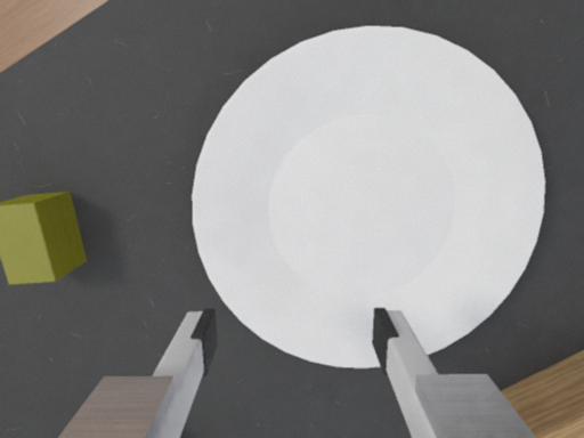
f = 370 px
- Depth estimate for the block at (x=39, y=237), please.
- 23.1 centimeters
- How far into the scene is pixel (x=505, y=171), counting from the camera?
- 23.8 centimeters
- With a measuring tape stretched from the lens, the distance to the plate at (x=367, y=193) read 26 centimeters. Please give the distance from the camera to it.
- 26 centimeters
